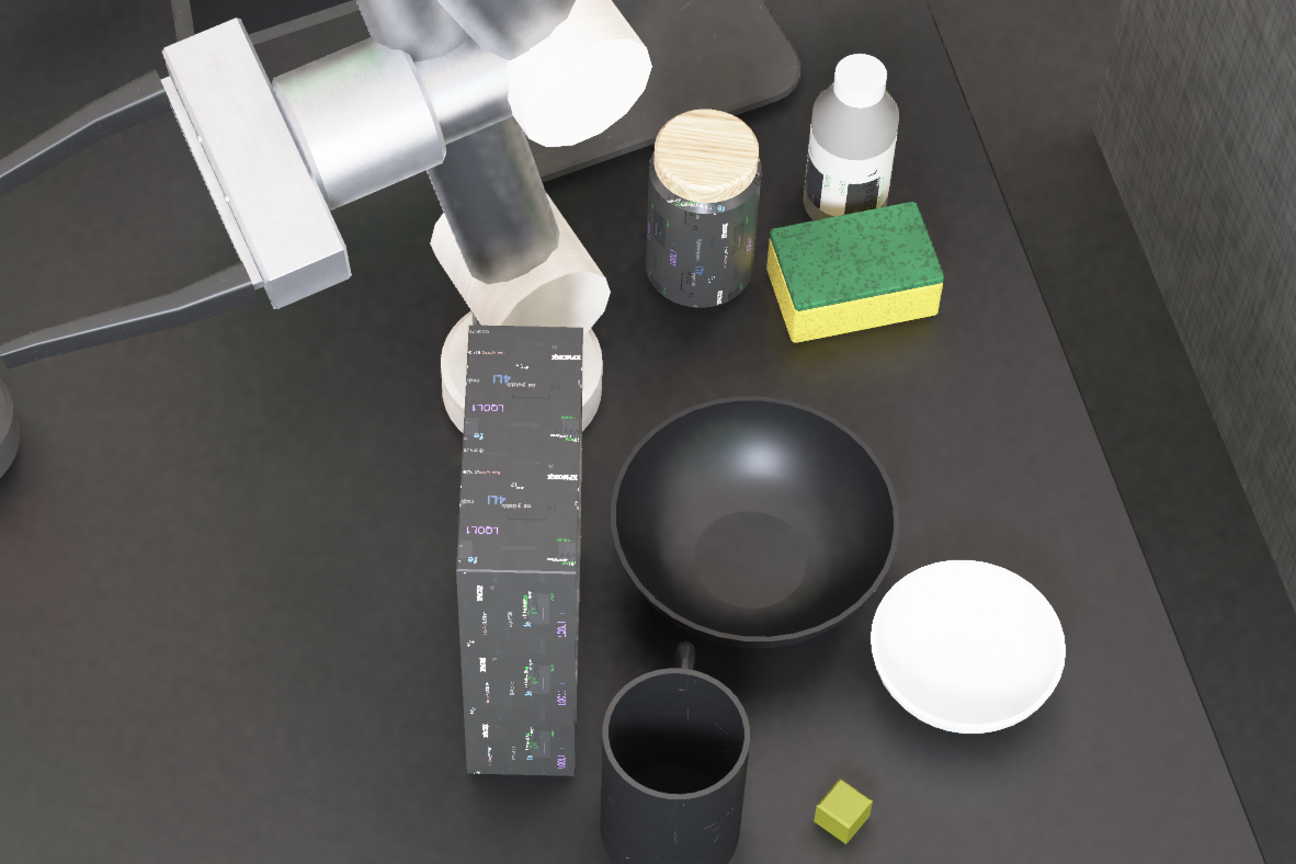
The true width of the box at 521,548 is 0.06 m.
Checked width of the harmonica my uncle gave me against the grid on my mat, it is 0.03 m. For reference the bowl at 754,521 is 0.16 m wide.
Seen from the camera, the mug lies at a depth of 1.67 m.
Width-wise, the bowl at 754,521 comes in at 0.16 m.
